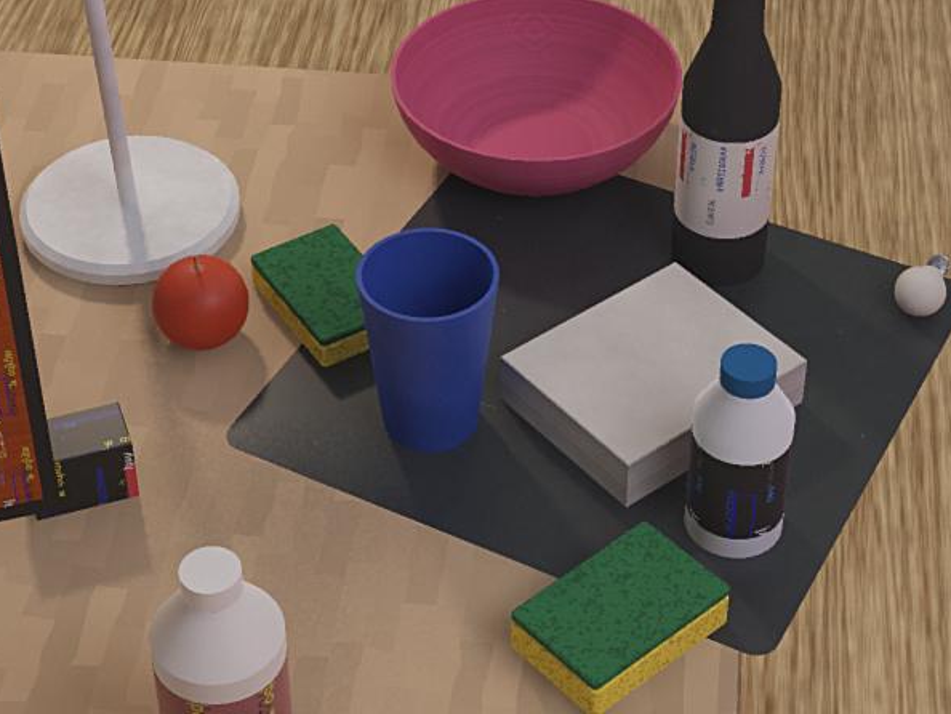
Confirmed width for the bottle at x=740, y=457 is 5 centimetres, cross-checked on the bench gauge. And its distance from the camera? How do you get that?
True size ~ 5.0 cm (from the question)
Edge pixels: (691, 444), (789, 455)
Size in the image = sqrt((789 - 691)**2 + (455 - 444)**2) = 99 px
Focal length ~ 2240 px
Distance from the camera = focal length * true size / size in the image = 2240 * 5.0 / 99 = 113.1 cm
